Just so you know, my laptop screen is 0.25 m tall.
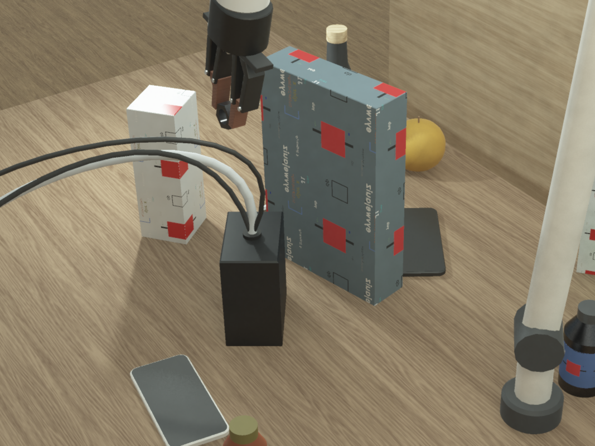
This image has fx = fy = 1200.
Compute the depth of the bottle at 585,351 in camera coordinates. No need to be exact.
It's 1.4 m away.
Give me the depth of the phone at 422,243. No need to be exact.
The phone at 422,243 sits about 1.7 m away.
